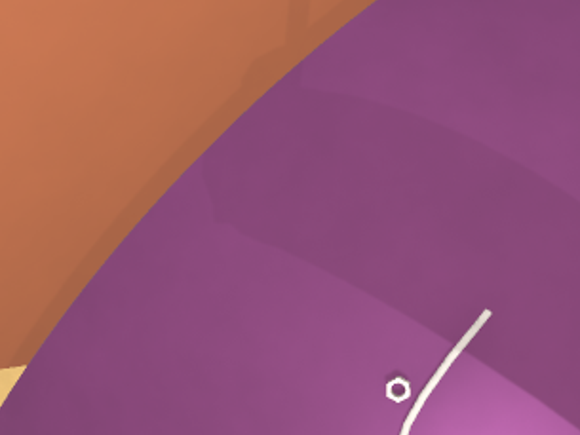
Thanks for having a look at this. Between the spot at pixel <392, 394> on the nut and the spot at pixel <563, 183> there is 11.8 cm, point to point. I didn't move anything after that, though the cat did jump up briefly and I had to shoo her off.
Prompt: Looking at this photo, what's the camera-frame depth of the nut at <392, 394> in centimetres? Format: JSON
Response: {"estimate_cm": 17.5}

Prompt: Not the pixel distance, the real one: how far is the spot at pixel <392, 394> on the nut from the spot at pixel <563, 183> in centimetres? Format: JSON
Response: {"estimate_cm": 11.8}

